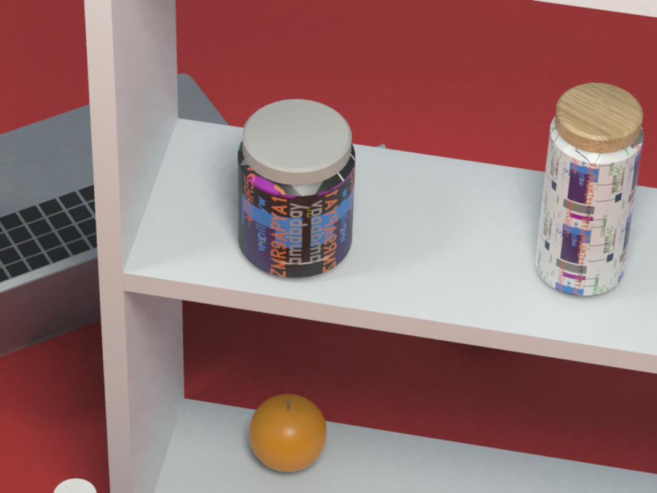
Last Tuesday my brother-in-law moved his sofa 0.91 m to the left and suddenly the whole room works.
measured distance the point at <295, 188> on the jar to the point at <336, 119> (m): 0.06
